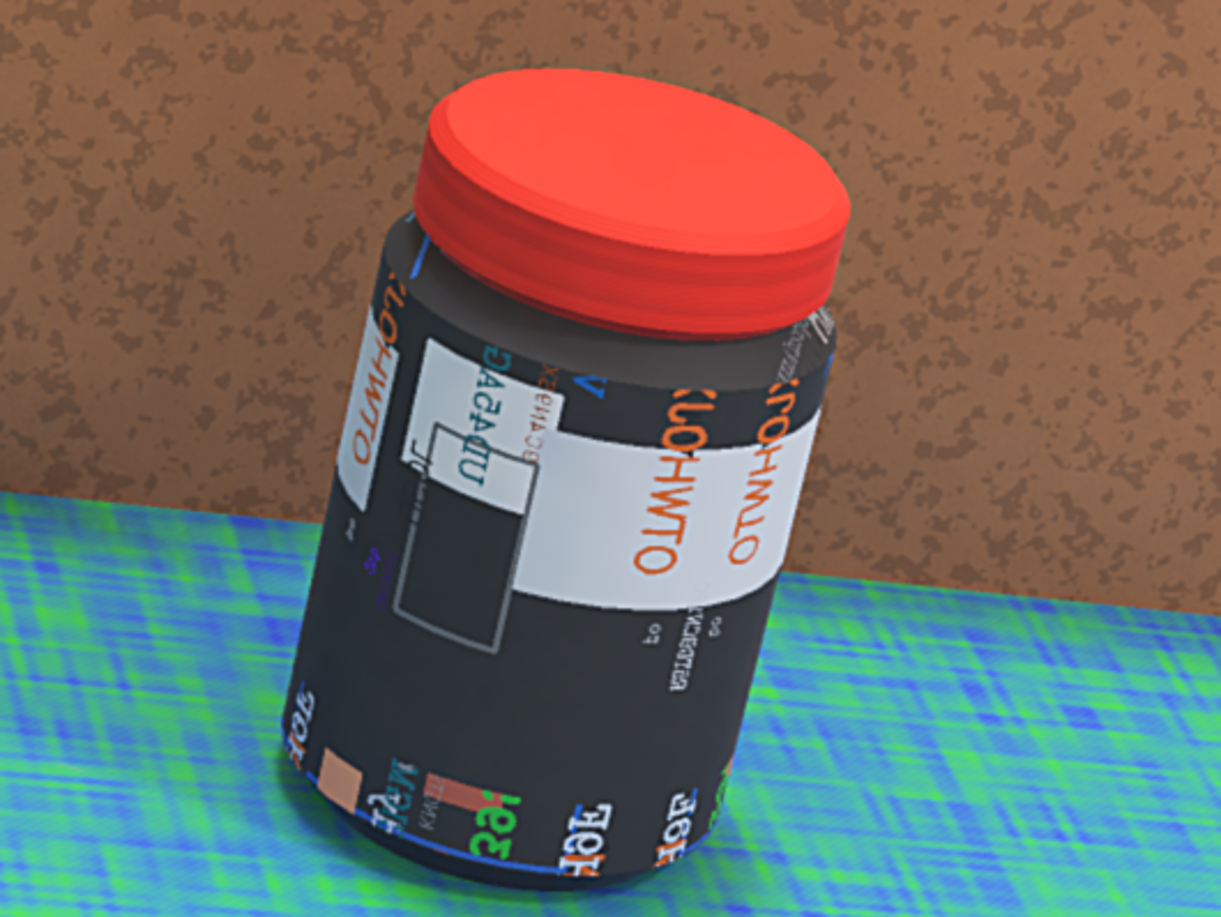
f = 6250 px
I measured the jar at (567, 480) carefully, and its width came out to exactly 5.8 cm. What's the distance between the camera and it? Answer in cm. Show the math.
Physical span ≈ 5.8 cm (as stated)
Edges: (345, 427), (785, 536)
Span in pixels = √((785 − 345)² + (536 − 427)²) = 453 px
Distance = focal length × physical span / span in pixels = 6250 × 5.8 / 453 = 80.0 cm
